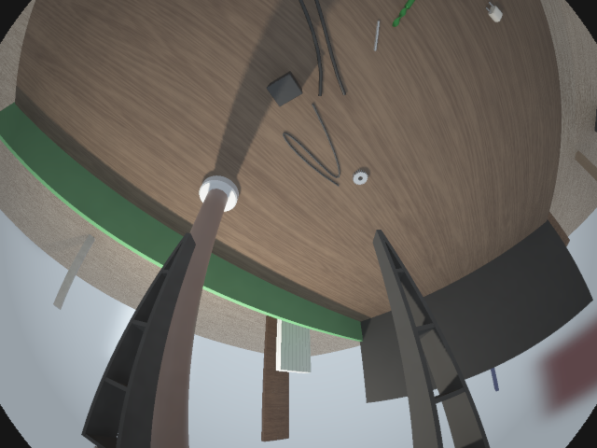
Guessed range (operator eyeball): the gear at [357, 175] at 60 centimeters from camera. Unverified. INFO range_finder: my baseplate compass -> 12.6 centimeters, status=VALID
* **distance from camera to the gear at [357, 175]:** 43.3 centimeters
